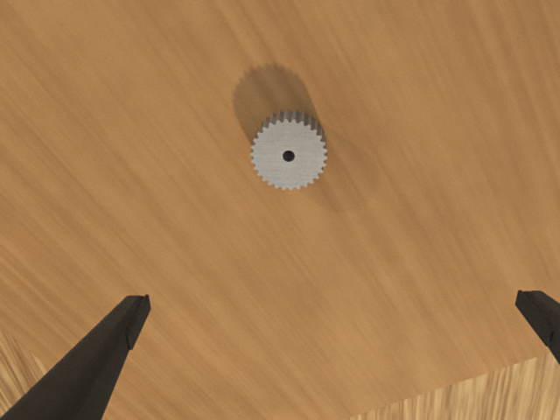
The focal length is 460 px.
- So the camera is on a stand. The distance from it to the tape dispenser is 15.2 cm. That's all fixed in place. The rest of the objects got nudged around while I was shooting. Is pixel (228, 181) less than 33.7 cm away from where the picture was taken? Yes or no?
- yes
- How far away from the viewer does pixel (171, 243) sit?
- 24.3 cm
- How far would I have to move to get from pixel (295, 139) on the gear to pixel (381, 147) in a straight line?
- 4.2 cm
